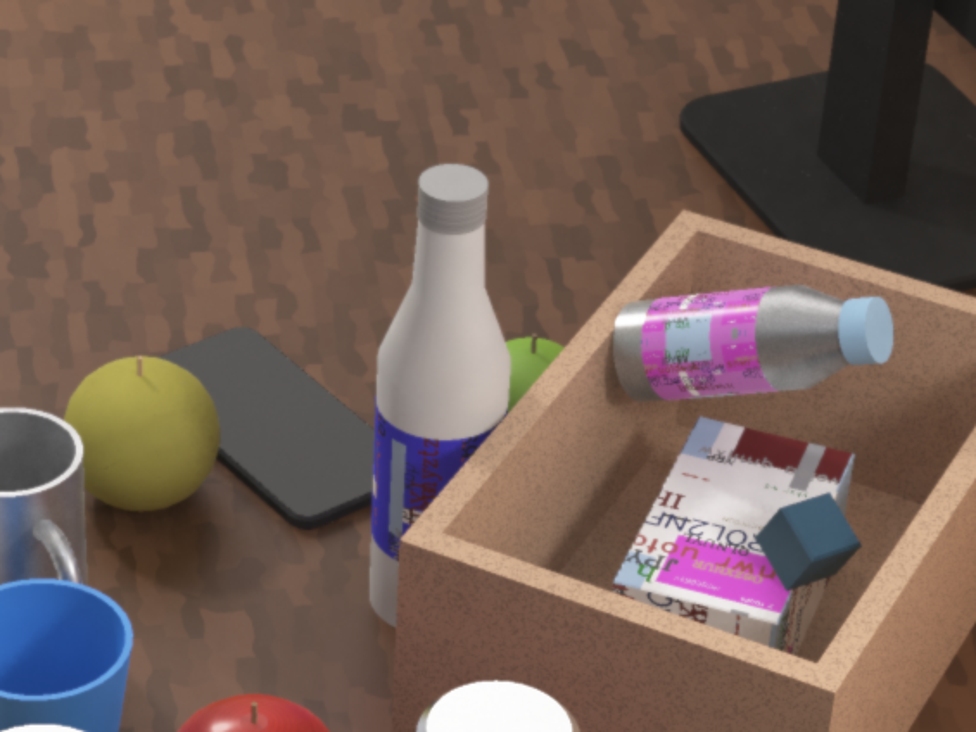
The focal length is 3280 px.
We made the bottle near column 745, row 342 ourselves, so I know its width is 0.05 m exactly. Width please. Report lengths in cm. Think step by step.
Physical size = 5.0 cm (as stated)
There's nothing to calculate: the width is 5.0 cm.
